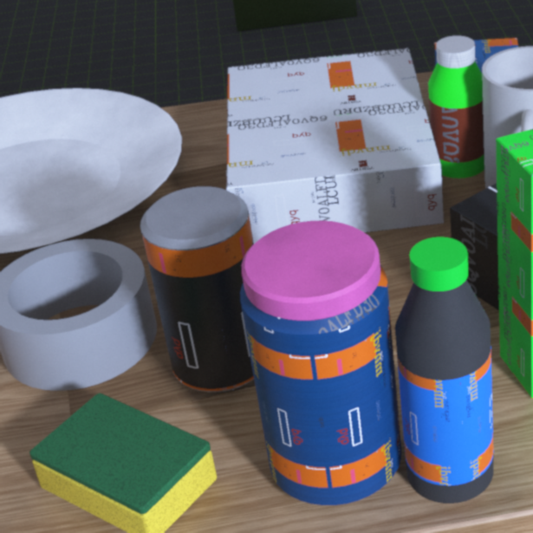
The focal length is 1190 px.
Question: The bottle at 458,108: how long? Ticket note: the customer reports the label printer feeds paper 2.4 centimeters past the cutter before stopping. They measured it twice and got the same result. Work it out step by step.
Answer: Distance ≈ 95.0 cm
Opposite edges: (454, 36), (458, 178)
Apparent size = √((458 − 454)² + (178 − 36)²) = 142 px
True size = distance × apparent size / focal length = 95.0 × 142 / 1190 = 11.3 cm
